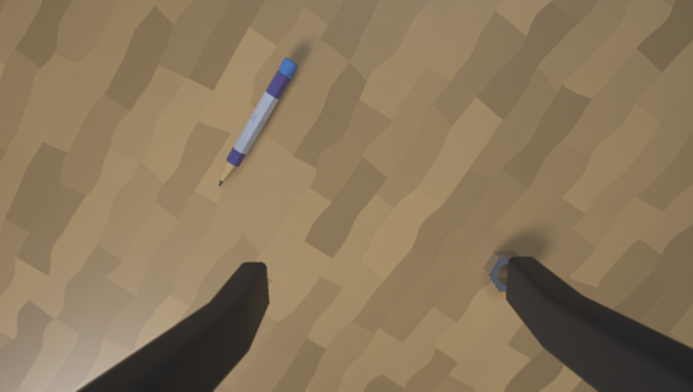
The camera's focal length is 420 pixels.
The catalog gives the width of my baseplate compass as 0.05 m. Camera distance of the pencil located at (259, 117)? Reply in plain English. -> The depth is 0.285 m.
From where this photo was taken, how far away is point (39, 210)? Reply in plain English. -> Depth: 0.318 m.
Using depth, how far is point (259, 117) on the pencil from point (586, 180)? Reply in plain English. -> Looks like 0.231 m.
